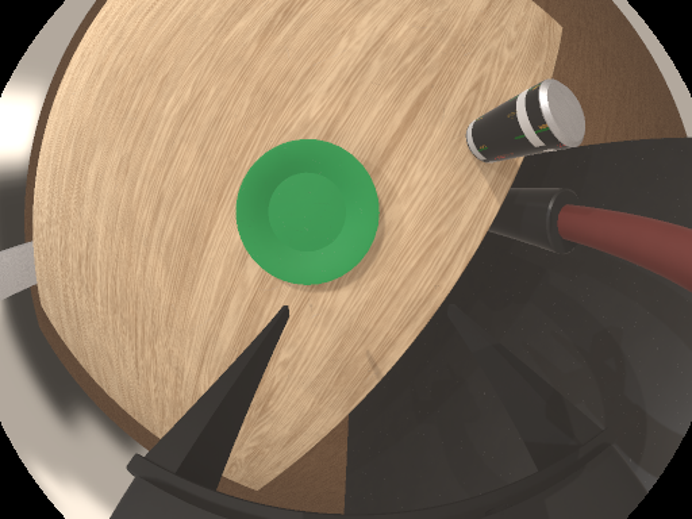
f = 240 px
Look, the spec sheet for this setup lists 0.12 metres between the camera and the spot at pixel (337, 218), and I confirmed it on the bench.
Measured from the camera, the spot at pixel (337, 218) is 0.12 metres away.
